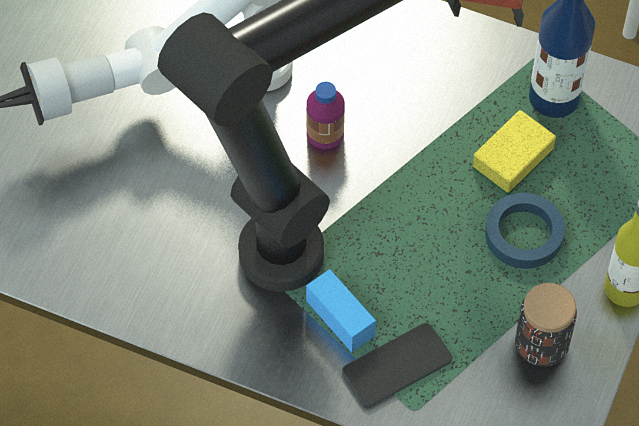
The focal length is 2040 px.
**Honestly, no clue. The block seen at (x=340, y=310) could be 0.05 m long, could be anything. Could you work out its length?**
about 0.11 m

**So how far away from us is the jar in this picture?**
about 2.7 m

